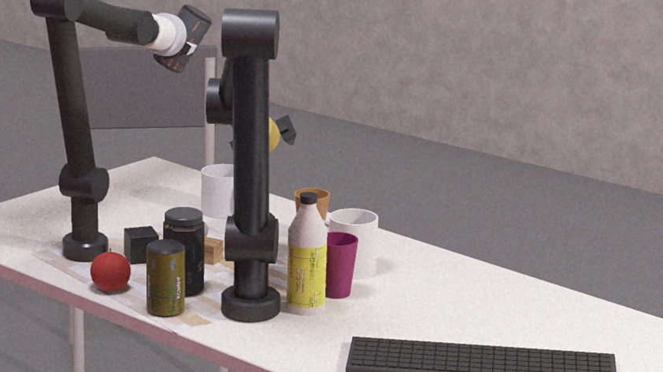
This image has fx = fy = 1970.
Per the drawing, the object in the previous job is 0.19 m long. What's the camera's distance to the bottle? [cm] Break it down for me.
Physical size ≈ 21.8 cm
Endpoints: (305, 315), (308, 192)
Apparent size = sqrt((308 - 305)^2 + (315 - 192)^2) = 123 px
Distance = focal length * physical size / apparent size = 1970 * 21.8 / 123 = 349.2 cm
